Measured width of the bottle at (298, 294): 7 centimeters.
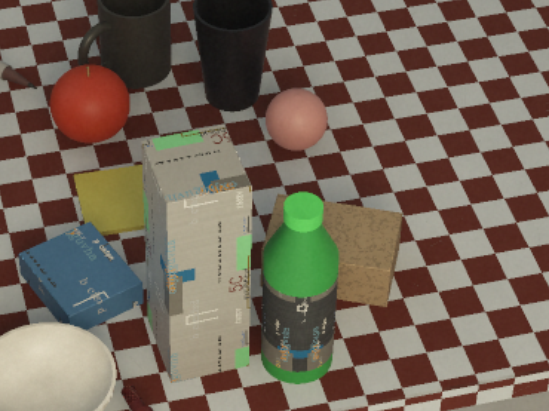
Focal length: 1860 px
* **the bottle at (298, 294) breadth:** 7 centimeters
